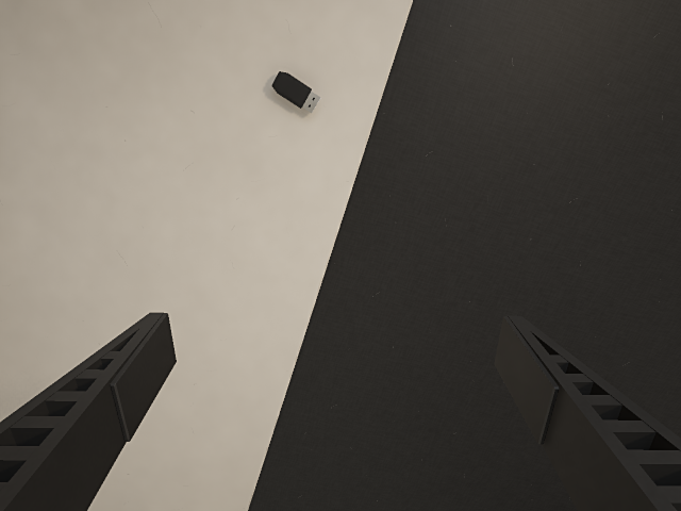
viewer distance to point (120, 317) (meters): 0.391
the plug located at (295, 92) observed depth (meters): 0.317
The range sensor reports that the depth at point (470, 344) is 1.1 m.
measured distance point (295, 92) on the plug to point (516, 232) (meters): 0.825
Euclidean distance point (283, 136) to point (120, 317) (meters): 0.232
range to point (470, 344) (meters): 1.1
